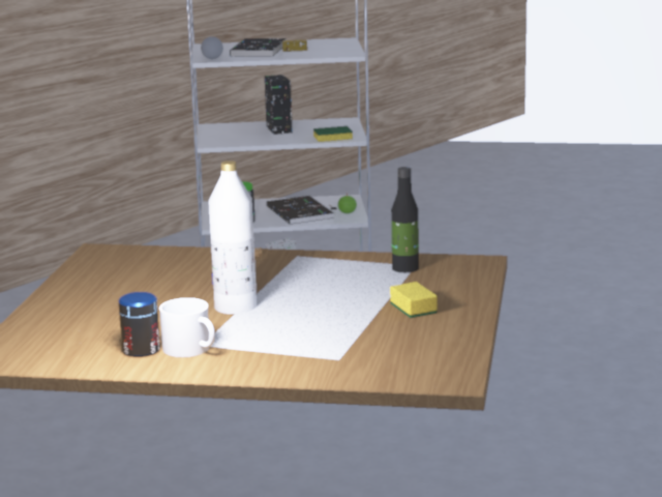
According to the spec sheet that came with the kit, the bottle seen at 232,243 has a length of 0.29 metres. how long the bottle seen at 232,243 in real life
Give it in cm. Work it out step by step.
True span ≈ 29.0 cm, as given
There's nothing to calculate: the length is 29.0 cm.
